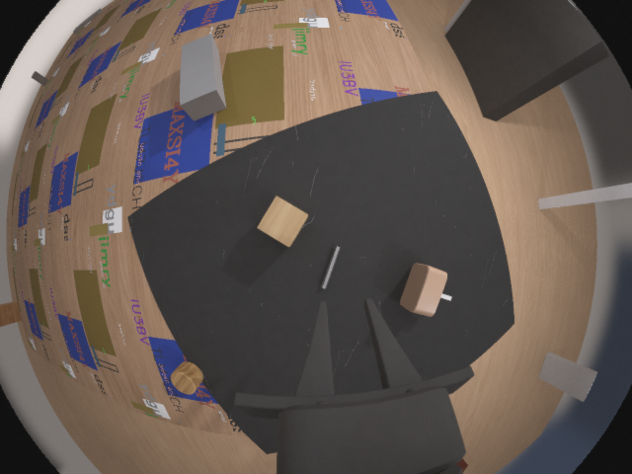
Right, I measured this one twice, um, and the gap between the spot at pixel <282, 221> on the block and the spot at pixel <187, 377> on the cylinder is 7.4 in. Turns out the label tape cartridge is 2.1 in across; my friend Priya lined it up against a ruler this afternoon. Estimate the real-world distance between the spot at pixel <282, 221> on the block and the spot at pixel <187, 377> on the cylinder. 7.4 in.
